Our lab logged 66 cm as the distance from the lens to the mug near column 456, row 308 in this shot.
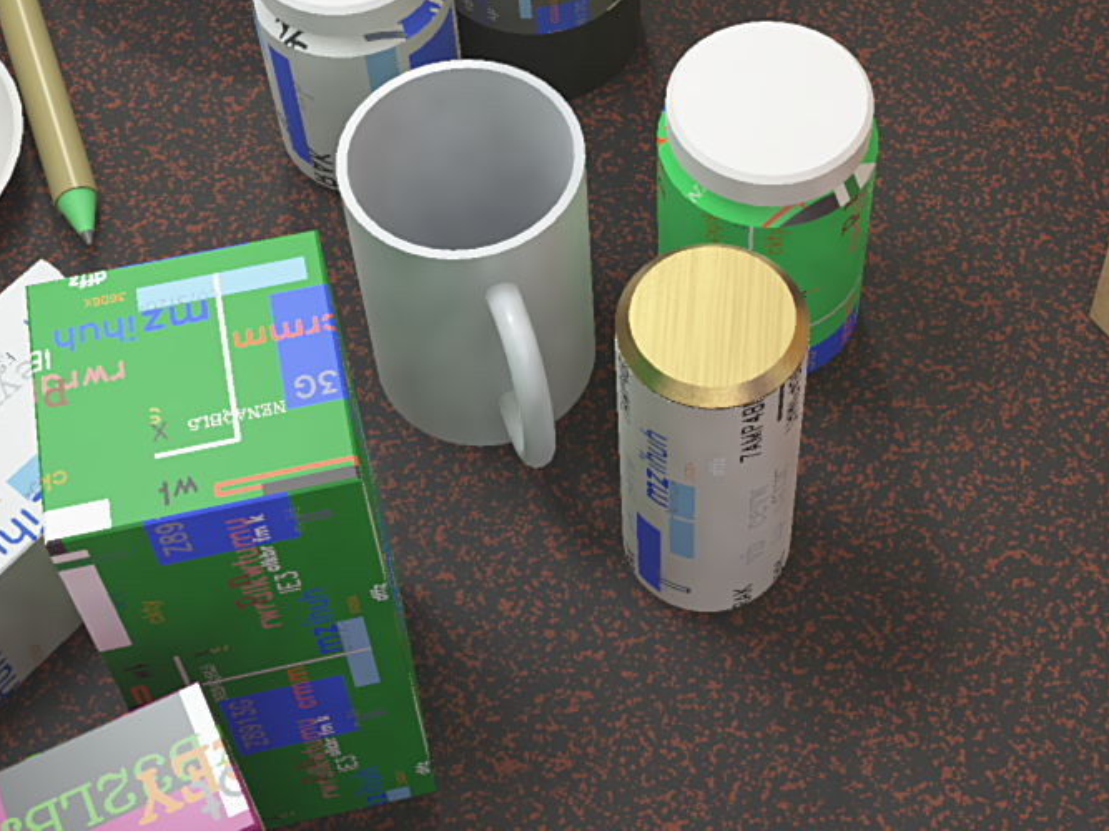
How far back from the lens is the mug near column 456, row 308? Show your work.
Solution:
Depth ≈ 66.0 cm (your figure)
Answer: 66.0 cm
